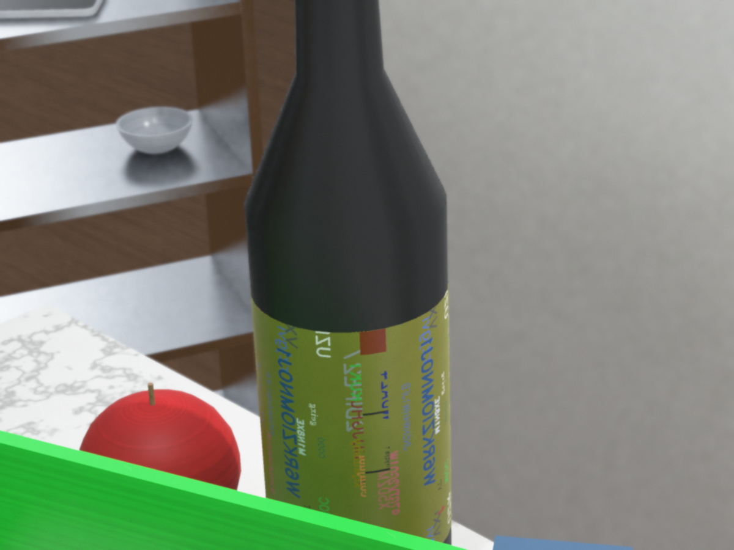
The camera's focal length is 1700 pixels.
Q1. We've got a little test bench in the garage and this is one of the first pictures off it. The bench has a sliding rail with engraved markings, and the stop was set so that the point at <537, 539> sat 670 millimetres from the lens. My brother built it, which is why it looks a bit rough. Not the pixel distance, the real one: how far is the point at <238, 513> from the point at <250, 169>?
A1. 1184 millimetres

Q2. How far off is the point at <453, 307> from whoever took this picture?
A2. 1088 millimetres

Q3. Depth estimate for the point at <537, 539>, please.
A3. 670 millimetres

